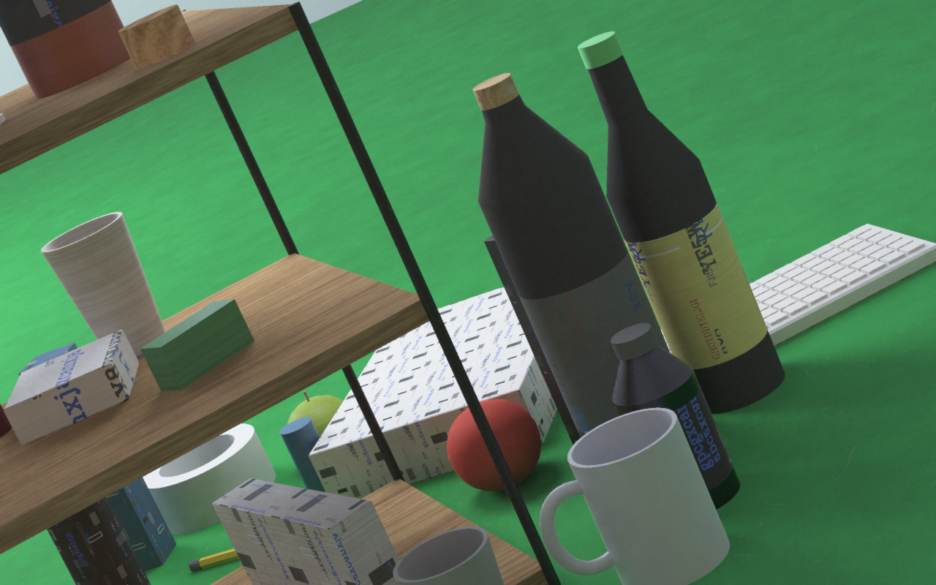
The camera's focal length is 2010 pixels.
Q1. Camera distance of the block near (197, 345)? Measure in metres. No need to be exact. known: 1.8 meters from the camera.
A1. 1.8 meters.

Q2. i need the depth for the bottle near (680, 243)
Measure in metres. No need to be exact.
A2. Approximately 2 meters.

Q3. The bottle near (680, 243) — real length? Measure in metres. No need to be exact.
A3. Approximately 0.4 meters.

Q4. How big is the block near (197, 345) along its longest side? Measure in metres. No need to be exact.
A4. Approximately 0.1 meters.

